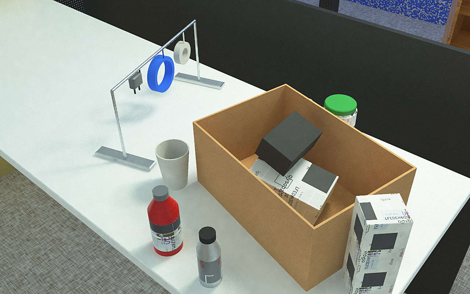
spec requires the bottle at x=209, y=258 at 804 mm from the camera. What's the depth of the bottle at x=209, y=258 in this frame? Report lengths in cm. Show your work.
True size ≈ 4.2 cm
Endpoints: (197, 258), (221, 256)
Apparent size = √((221 - 197)² + (258 - 256)²) = 24 px
Focal length ≈ 490 px
Depth = focal length · true size / apparent size = 490 · 4.2 / 24 = 85.8 cm
